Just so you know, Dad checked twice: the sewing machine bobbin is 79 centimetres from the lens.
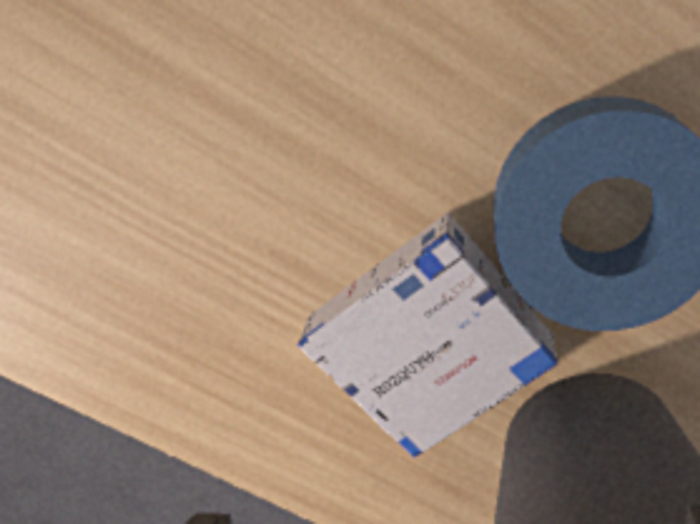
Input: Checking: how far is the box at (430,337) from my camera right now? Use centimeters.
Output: 23.3 cm.
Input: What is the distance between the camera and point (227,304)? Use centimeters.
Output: 26.3 cm.
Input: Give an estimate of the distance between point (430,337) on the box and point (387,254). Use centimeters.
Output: 3.2 cm.
